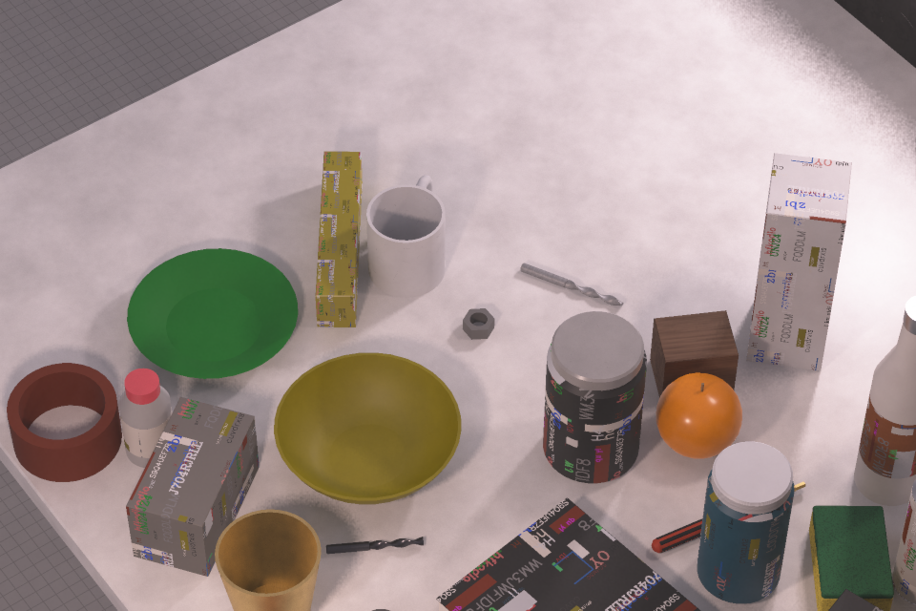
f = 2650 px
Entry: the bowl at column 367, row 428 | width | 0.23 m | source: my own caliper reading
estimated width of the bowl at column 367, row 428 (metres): 0.23
